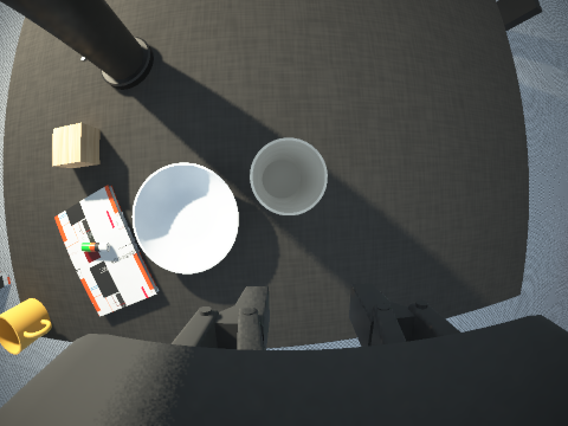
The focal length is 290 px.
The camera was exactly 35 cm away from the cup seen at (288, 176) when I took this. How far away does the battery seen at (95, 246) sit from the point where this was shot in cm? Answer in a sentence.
It's 31.2 cm away.

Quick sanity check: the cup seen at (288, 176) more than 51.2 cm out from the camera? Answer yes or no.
No.

